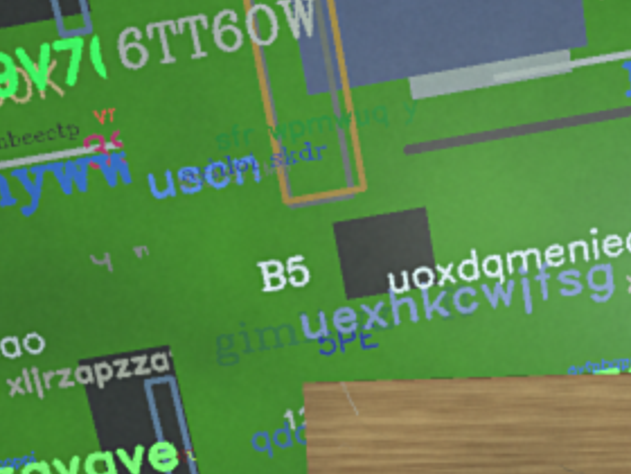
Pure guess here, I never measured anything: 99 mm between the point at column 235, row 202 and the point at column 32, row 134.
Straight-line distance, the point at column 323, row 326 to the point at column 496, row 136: 86 mm.
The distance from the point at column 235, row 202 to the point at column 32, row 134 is 69 mm.
